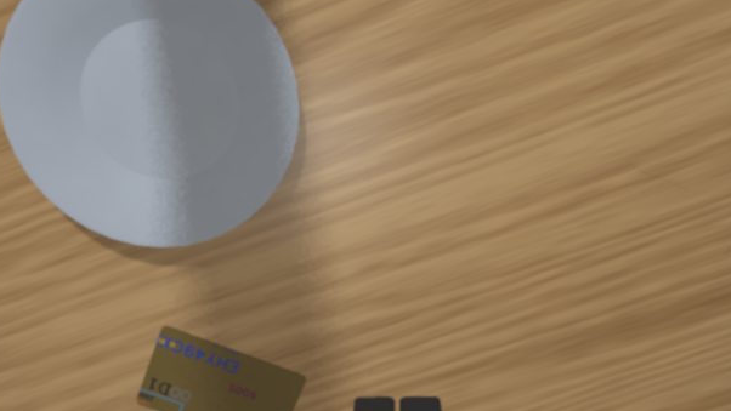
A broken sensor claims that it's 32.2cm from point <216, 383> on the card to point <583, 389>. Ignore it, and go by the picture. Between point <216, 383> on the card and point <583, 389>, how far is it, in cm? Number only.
21

